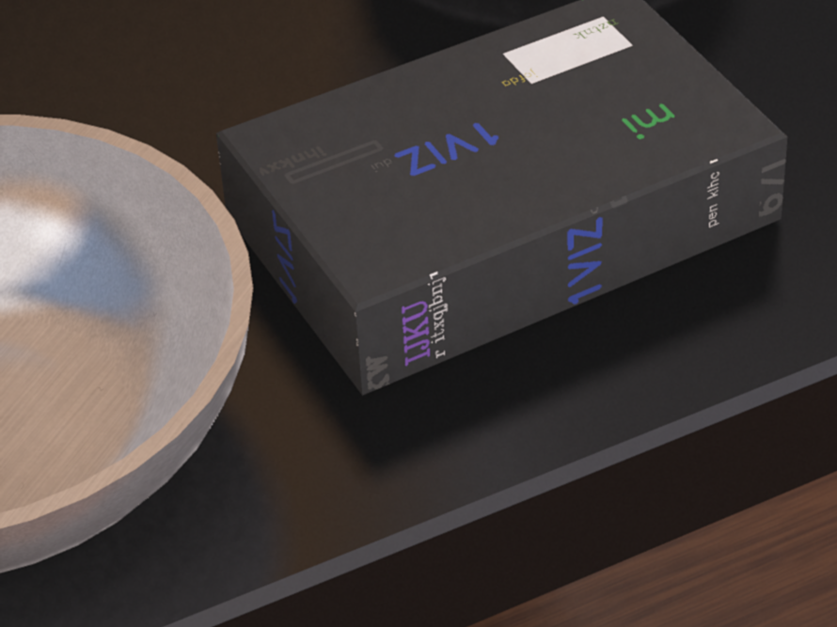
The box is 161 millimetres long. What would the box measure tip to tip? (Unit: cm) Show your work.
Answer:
Actual size: about 16.1 cm (from the question)
There's nothing to calculate: the length is 16.1 cm.
